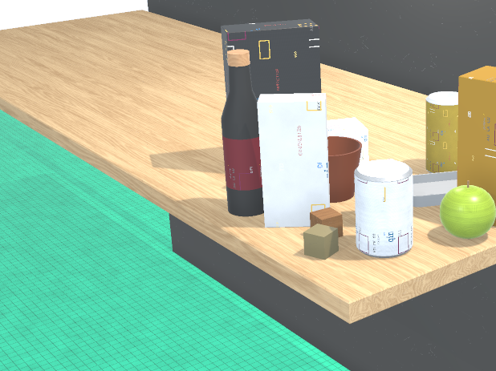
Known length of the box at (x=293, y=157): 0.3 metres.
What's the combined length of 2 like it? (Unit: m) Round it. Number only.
0.6
